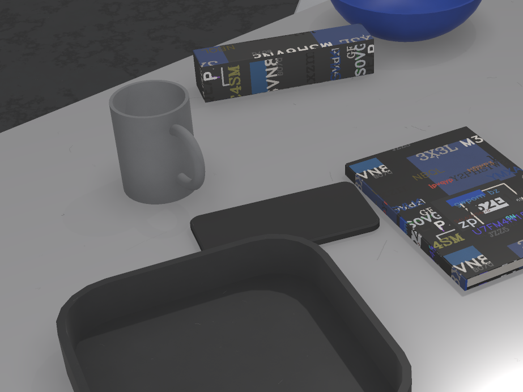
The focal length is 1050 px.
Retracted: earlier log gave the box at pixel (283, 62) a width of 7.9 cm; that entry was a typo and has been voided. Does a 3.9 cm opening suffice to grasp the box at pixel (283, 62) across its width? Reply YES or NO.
NO.
